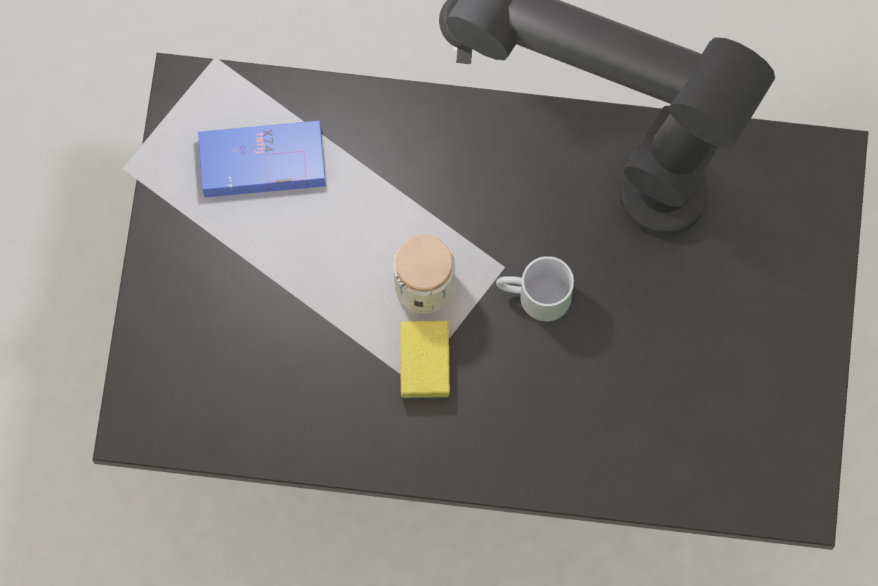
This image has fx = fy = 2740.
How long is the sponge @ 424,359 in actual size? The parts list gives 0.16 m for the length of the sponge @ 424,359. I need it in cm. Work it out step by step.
Real size = 16.0 cm, as given
So the length is 16.0 cm.
